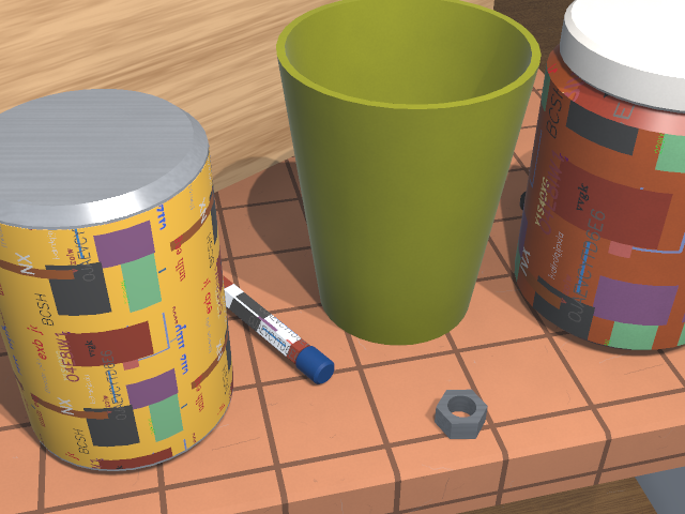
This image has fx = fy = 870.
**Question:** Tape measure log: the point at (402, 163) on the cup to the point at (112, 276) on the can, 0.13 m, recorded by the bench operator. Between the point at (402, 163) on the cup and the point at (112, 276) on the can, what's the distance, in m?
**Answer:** 0.13 m.

